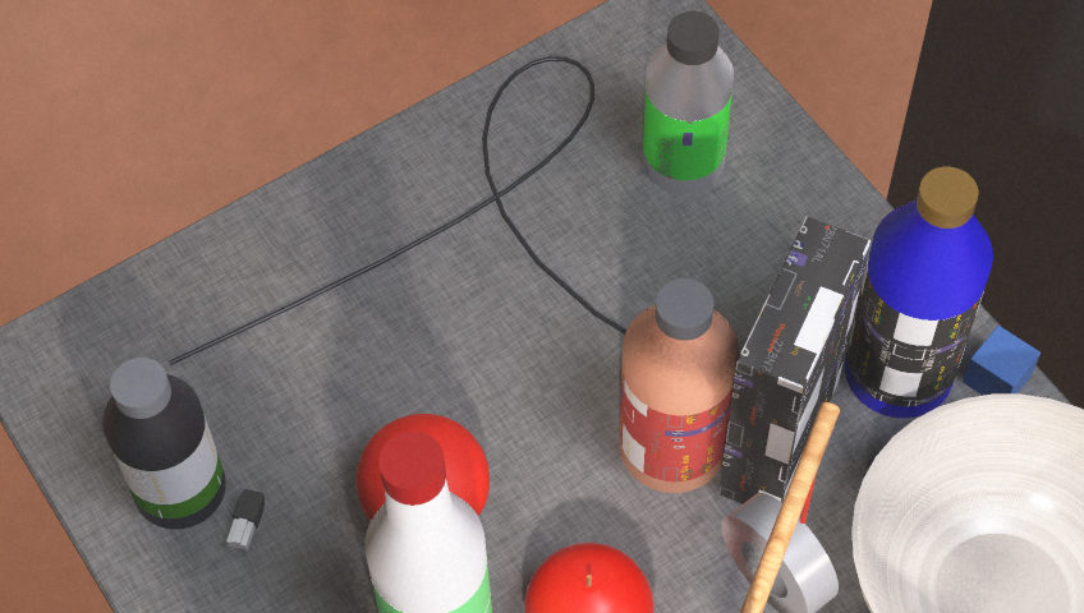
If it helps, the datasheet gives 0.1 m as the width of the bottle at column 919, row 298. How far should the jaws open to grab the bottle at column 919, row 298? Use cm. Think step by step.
Actual size ≈ 10.0 cm, as given
Answer: 10.0 cm
